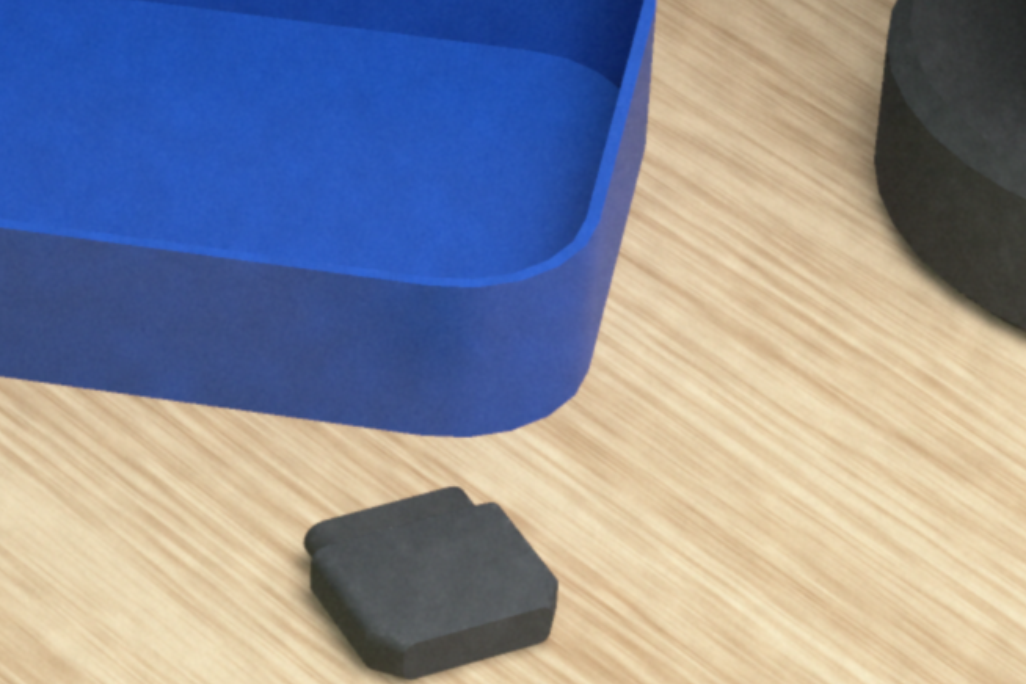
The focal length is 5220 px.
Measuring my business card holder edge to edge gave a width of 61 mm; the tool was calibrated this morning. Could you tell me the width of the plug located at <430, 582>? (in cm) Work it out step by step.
Depth ≈ 87.0 cm
Endpoints: (326, 611), (537, 553)
Apparent size = √((537 - 326)² + (611 - 553)²) = 219 px
Actual size = depth · apparent size / focal length = 87.0 · 219 / 5220 = 3.6 cm
